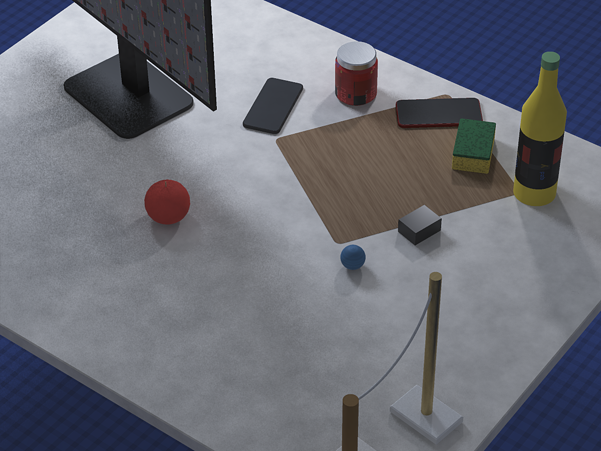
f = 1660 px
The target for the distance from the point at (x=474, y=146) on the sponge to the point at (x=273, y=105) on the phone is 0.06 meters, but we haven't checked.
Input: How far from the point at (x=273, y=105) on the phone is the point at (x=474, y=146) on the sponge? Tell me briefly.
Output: Roughly 0.4 meters.
